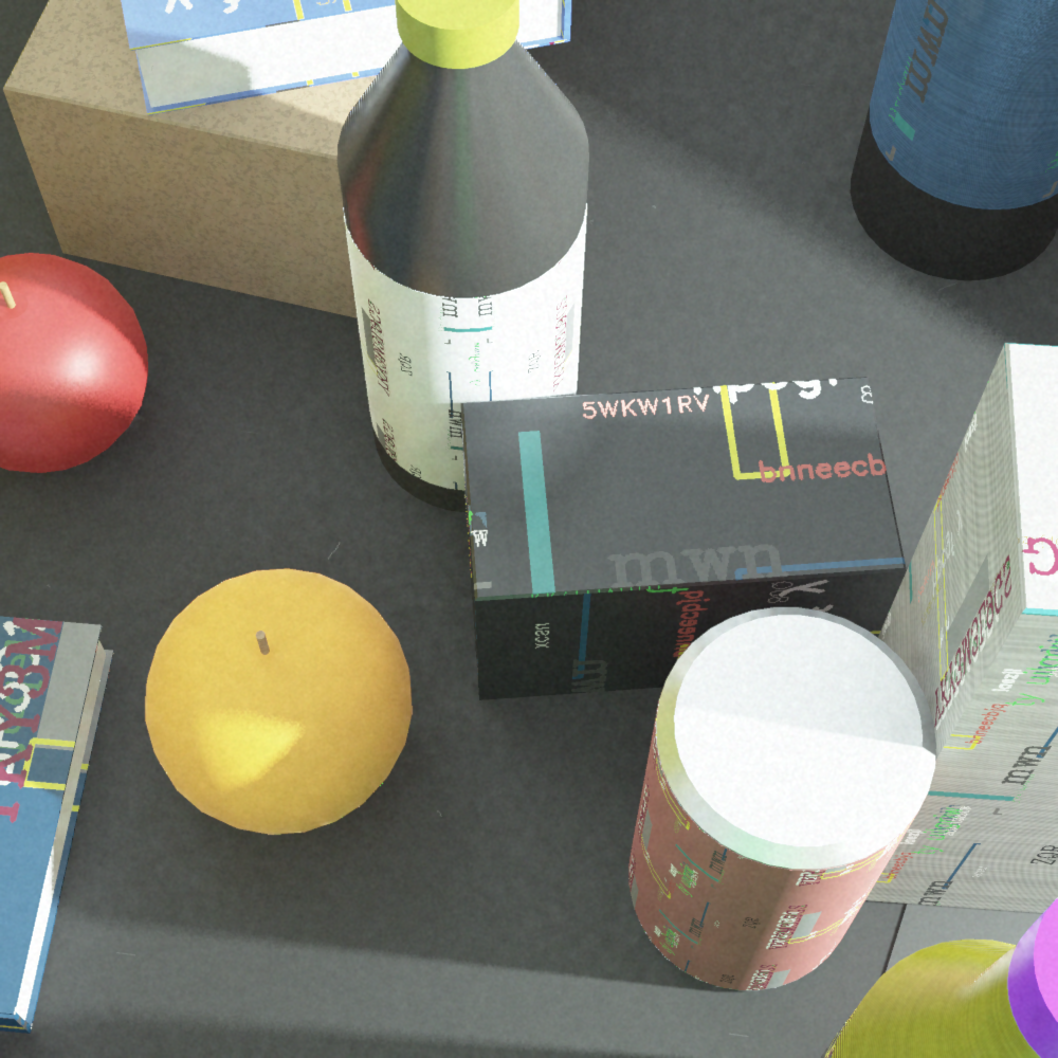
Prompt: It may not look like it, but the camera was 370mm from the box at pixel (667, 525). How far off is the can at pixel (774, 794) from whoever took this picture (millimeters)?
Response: About 304mm.

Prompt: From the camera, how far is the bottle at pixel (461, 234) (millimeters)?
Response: About 338mm.

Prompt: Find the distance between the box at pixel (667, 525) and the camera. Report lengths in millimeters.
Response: 370mm.

